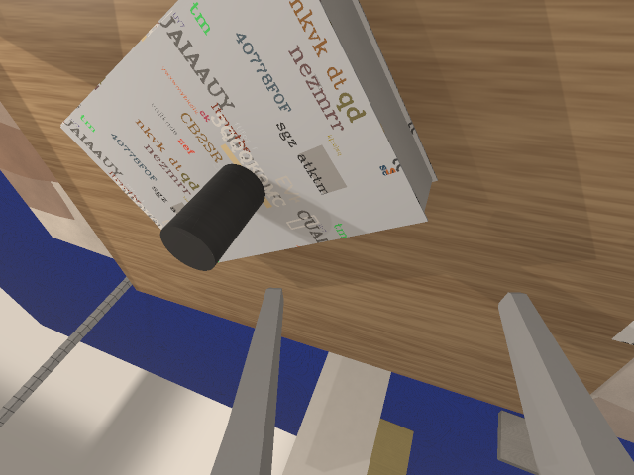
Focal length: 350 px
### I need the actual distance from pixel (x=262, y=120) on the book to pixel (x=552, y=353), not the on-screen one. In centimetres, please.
13.5 centimeters.

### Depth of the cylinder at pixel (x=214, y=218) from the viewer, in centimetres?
15.3 centimeters.

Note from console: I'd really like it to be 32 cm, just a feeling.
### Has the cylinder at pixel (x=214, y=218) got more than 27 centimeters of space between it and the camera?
No.

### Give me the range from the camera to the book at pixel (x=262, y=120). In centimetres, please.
15.2 centimeters.

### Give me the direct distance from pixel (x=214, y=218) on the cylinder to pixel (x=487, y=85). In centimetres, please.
12.6 centimeters.

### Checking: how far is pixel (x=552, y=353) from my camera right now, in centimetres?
10.3 centimeters.

